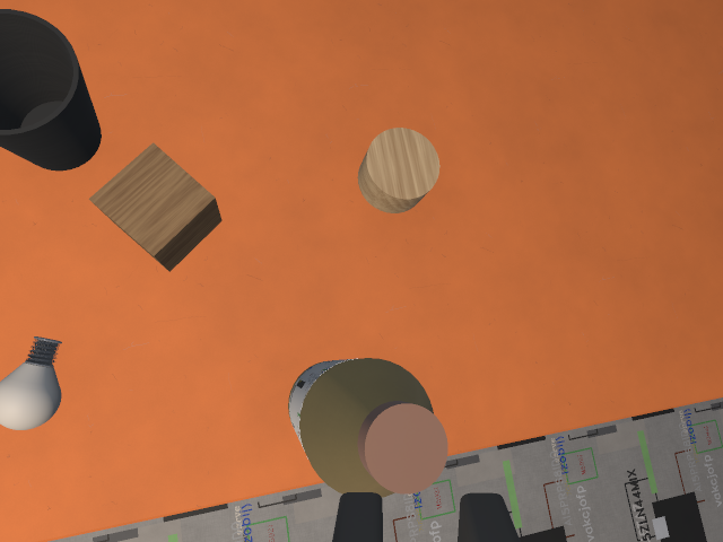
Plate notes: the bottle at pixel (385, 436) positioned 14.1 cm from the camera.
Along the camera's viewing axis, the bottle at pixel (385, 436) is 14.1 cm out.
